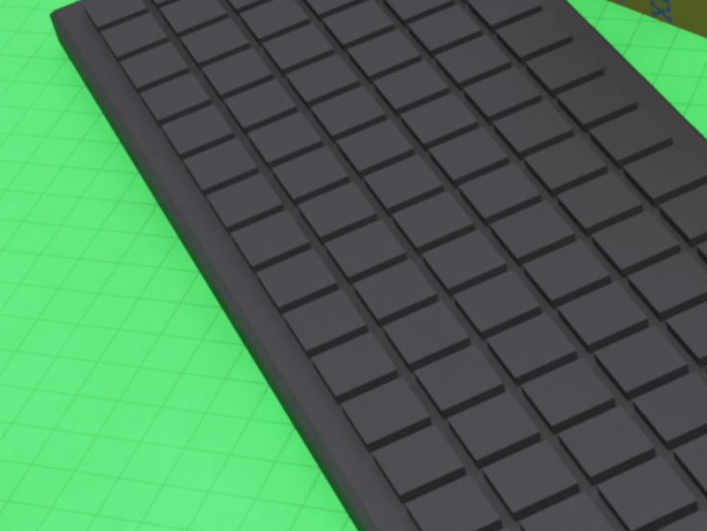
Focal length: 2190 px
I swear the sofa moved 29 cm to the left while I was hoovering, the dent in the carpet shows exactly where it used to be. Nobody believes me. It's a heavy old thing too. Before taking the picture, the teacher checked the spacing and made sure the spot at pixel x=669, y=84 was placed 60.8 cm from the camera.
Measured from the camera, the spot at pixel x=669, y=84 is 60.8 cm away.
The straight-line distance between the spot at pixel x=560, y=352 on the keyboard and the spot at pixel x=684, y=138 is 8.6 cm.
